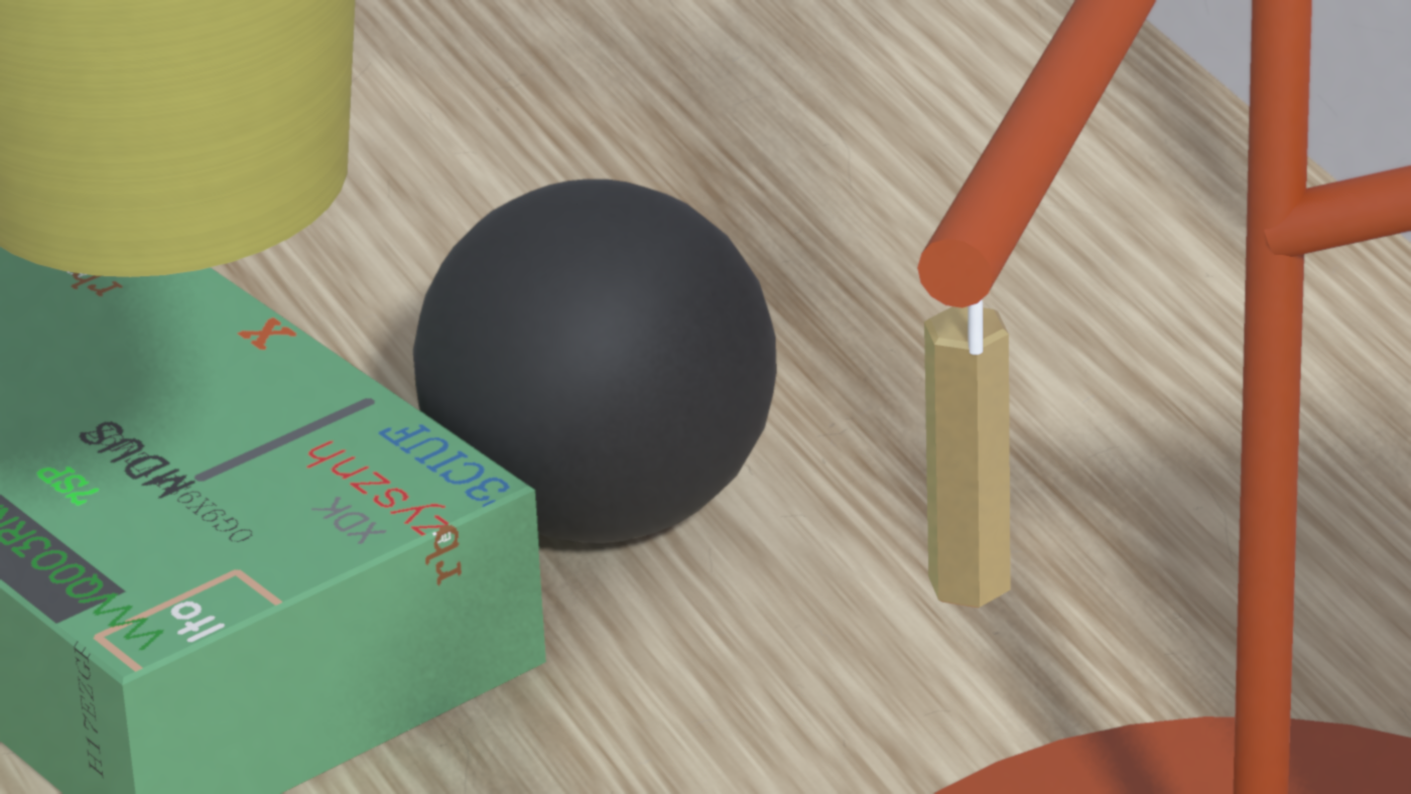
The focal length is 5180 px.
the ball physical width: 6.6 cm
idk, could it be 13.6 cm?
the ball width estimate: 6.6 cm
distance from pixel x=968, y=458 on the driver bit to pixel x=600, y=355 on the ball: 33.4 cm
